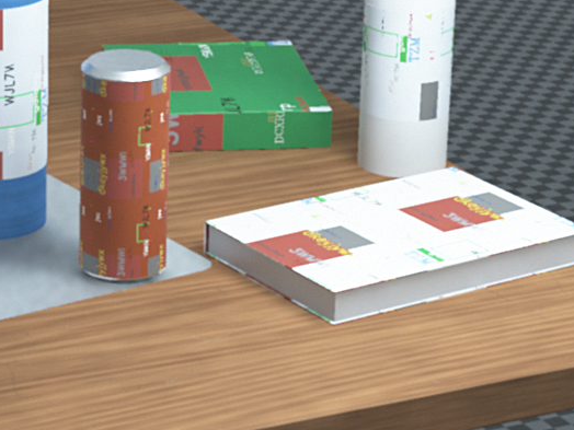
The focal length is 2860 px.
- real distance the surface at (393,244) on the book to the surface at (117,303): 0.18 meters
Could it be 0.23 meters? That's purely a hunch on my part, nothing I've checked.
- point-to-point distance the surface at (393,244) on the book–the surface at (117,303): 0.18 meters
